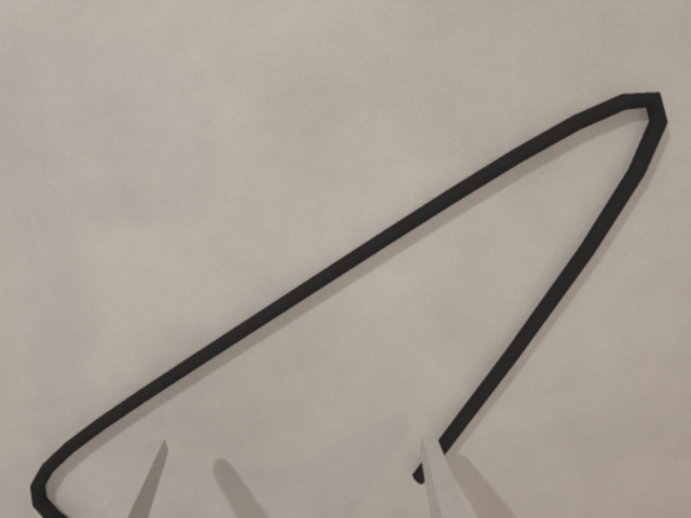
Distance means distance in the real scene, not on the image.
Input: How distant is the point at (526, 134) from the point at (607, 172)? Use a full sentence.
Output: Taking depth into account, the point at (607, 172) and the point at (526, 134) are 2.4 cm apart.
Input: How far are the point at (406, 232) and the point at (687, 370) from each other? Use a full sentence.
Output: In the real scene, the point at (406, 232) and the point at (687, 370) are separated by 9.6 cm, point to point.
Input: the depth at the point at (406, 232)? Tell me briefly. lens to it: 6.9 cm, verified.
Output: The camera depth at the point at (406, 232) is 6.9 cm.
